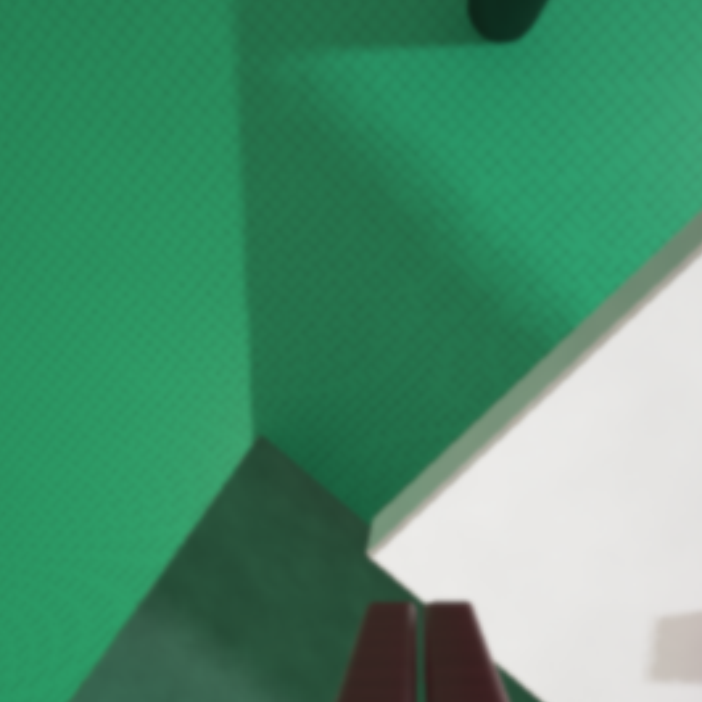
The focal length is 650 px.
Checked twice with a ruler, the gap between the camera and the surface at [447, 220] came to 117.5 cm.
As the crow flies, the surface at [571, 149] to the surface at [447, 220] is 24.8 cm.
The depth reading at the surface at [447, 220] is 117.5 cm.
